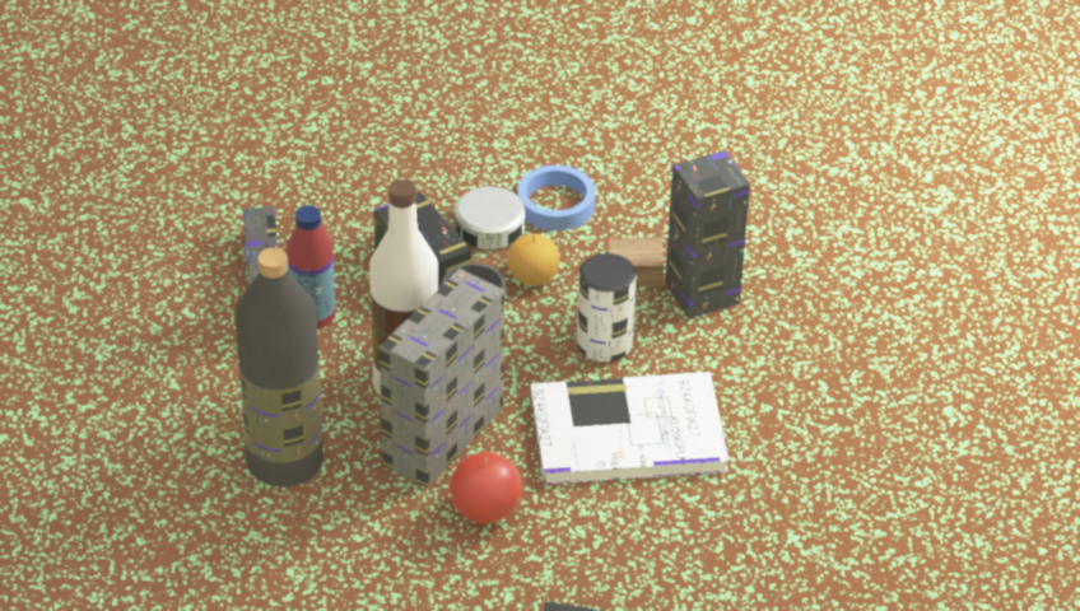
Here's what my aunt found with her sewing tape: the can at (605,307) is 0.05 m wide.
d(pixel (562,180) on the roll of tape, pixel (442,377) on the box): 0.42 m.
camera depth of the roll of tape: 2.92 m.
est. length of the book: 0.16 m.
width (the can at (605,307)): 0.05 m.
